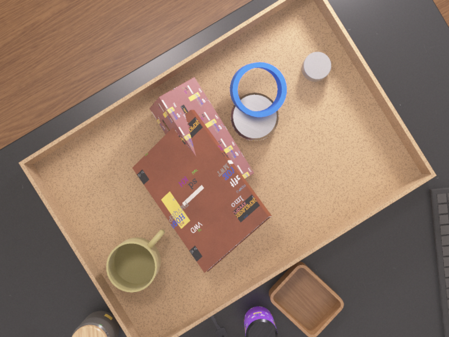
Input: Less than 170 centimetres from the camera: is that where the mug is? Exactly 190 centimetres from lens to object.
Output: No
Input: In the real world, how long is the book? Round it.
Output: About 29 centimetres
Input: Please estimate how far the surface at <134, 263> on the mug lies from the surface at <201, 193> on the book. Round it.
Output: About 26 centimetres
